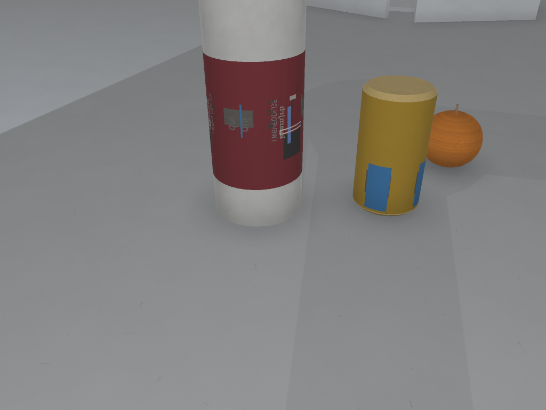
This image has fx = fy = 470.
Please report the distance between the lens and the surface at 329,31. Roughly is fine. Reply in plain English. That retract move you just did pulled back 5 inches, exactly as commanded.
Roughly 48 inches from the viewpoint.
